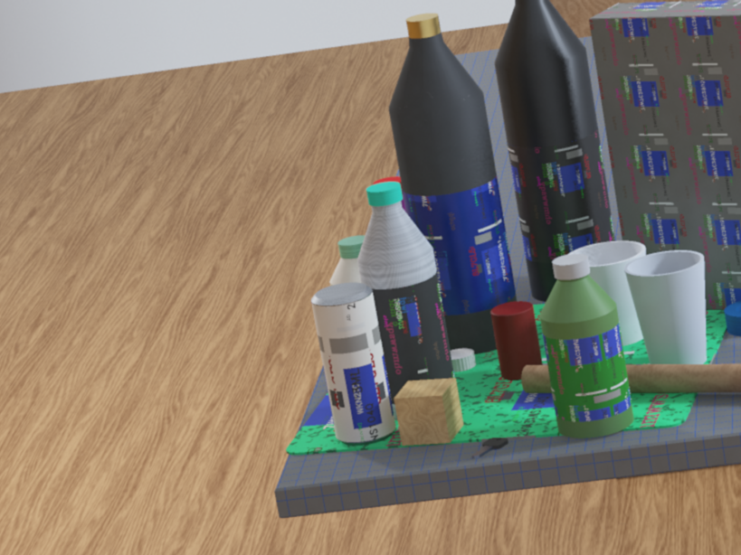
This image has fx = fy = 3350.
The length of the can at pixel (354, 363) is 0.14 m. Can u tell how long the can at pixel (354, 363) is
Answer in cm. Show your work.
True size = 14.0 cm (given)
So the length is 14.0 cm.
